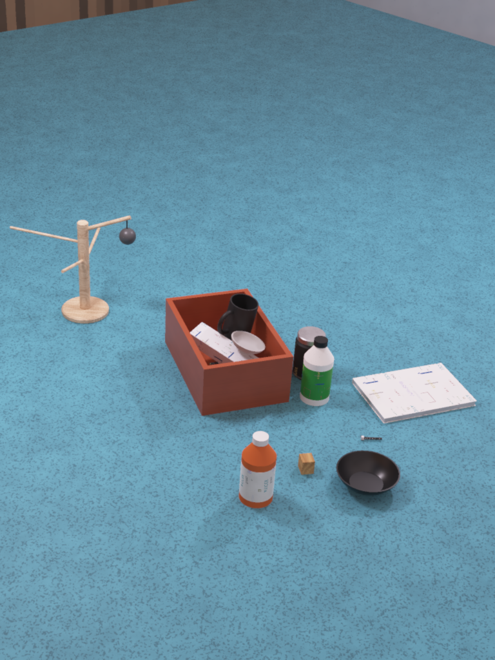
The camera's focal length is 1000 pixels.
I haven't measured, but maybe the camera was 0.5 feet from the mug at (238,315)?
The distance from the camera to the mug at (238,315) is 7.3 feet.
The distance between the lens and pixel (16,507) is 6.1 feet.
